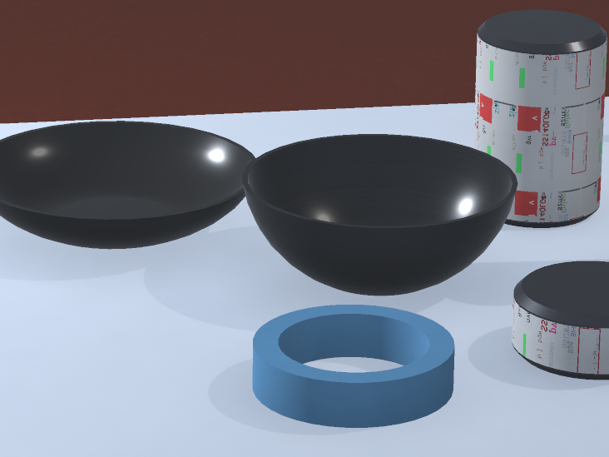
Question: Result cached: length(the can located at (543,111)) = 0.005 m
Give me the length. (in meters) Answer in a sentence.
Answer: That 0.005 m doesn't fit this picture. I'd estimate 0.13 m.

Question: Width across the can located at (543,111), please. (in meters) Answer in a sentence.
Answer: I'd put it at 0.07 m.

